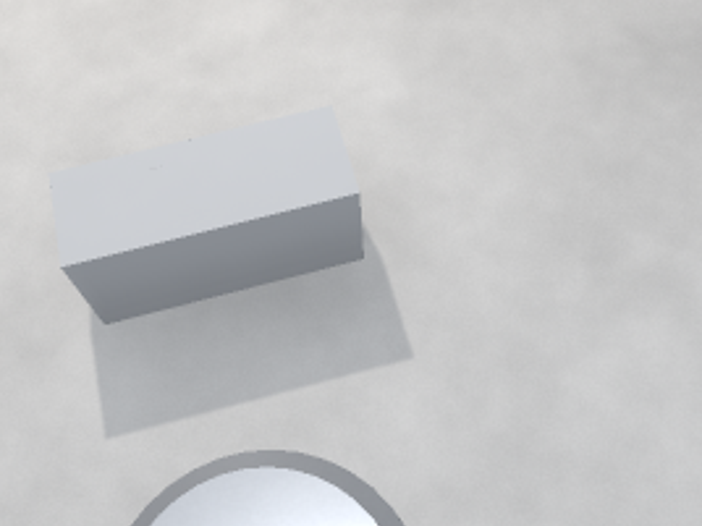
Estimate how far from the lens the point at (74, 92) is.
About 347 millimeters.
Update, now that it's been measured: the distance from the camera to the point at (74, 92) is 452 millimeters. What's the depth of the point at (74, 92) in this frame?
452 millimeters.
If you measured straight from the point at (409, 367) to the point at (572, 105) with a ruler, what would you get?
About 166 millimeters.
